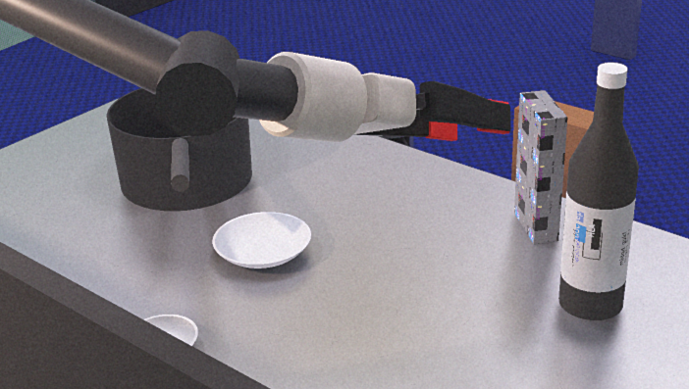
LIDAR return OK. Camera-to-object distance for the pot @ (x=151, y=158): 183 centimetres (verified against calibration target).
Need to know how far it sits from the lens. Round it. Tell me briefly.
The camera is 183 centimetres from the pot @ (x=151, y=158).
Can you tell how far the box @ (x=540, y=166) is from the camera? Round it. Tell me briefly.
It's 166 centimetres away.
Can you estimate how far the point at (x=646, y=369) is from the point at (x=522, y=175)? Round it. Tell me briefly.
It comes to 43 centimetres.
